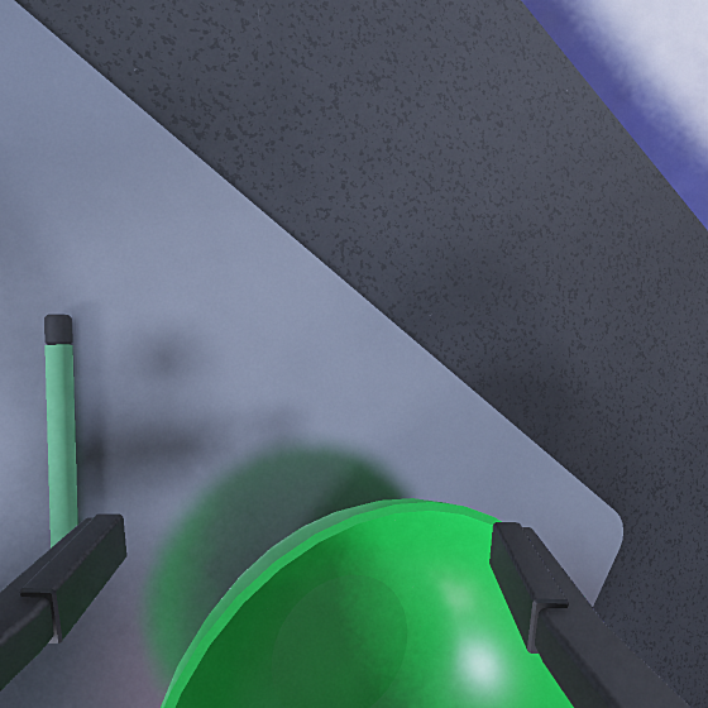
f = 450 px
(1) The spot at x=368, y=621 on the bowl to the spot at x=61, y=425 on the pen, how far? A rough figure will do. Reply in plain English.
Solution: It's about 0.16 meters.
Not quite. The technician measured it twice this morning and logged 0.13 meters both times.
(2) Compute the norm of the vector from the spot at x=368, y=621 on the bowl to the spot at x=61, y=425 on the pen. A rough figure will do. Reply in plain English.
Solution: 0.13 meters, as you mentioned.
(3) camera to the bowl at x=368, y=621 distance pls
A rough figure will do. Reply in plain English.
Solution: 0.17 meters from the camera.
